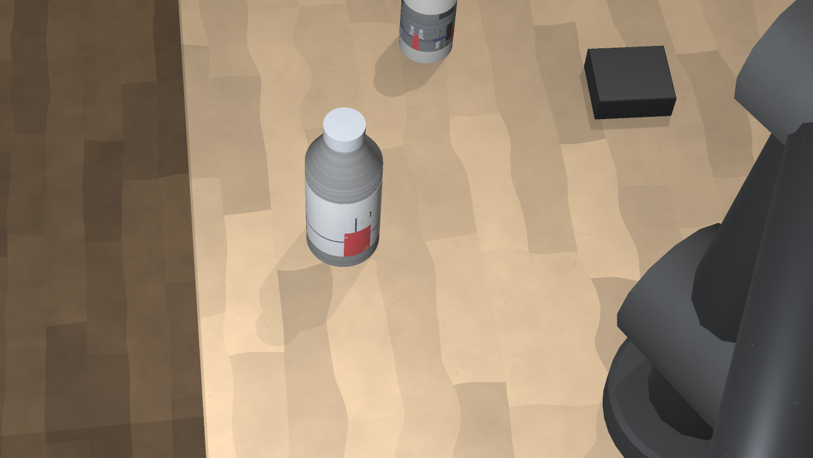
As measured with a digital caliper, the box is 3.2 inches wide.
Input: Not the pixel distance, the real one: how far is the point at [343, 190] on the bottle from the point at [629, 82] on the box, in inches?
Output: 13.8 inches
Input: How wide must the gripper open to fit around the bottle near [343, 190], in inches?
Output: 2.6 inches
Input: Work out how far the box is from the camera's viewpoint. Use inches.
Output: 57.2 inches
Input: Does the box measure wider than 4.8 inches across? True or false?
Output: false
